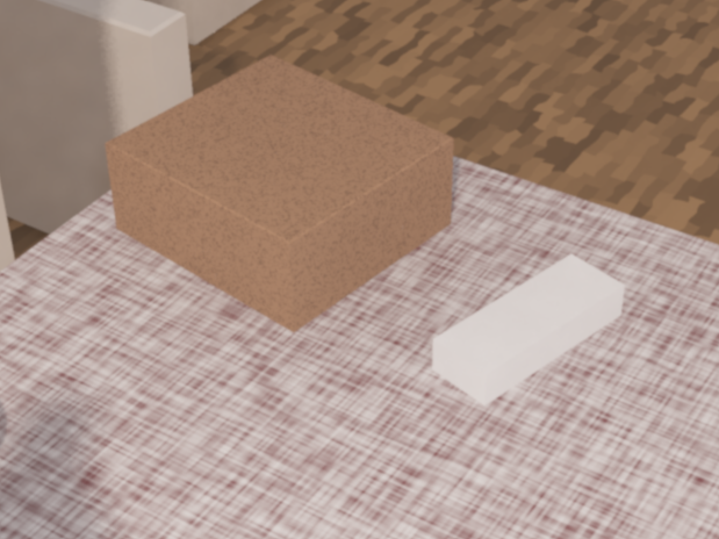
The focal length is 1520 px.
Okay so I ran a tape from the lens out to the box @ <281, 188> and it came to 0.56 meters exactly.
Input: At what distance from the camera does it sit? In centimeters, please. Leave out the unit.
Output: 56
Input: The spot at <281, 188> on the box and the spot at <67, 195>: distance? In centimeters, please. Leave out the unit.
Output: 90.4
